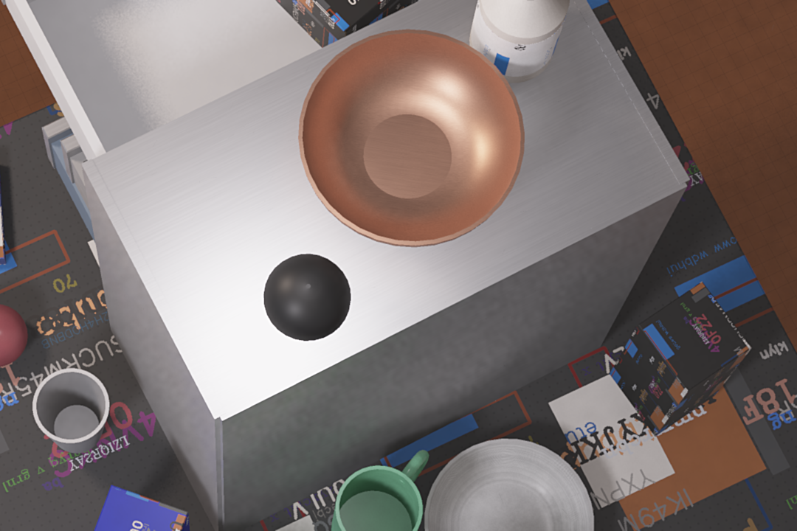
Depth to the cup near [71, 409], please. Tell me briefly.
2.52 m from the camera.
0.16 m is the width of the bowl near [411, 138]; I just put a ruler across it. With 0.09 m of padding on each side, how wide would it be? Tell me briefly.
That comes to 0.34 m.
